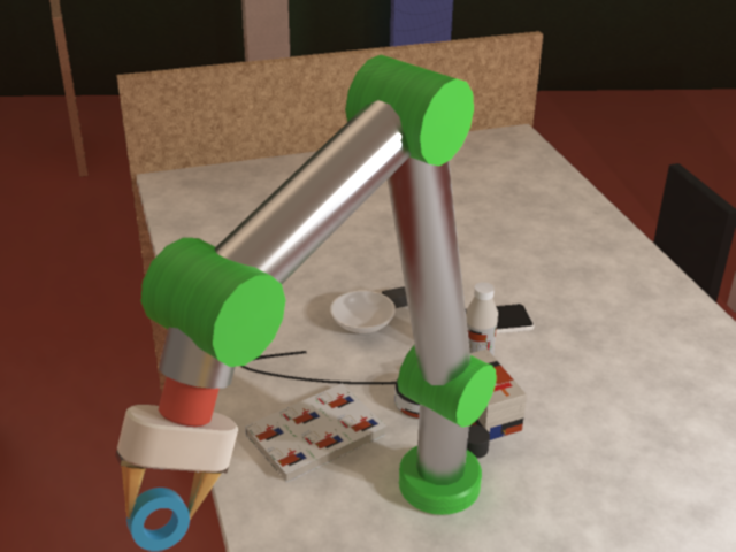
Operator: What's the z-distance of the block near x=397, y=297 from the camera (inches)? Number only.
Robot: 66.9
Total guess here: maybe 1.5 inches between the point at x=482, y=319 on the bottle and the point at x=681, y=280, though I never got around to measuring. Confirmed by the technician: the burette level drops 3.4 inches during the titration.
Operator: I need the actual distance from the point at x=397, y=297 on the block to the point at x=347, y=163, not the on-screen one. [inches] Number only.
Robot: 32.2
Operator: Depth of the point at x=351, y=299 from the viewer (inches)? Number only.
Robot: 66.9
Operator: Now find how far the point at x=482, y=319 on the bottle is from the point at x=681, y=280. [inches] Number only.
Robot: 19.6
